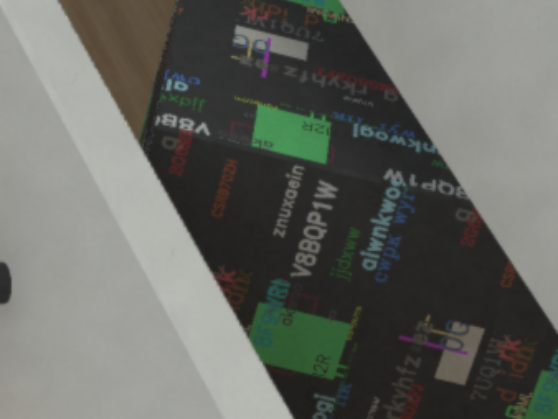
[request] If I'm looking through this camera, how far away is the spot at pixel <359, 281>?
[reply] 64.1 cm
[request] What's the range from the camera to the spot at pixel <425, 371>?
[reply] 65.2 cm
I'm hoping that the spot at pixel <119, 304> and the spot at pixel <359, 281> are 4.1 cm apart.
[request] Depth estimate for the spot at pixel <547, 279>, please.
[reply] 56.6 cm
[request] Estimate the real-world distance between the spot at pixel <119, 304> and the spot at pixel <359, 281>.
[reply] 7.1 cm
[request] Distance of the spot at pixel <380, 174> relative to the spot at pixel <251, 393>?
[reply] 8.7 cm
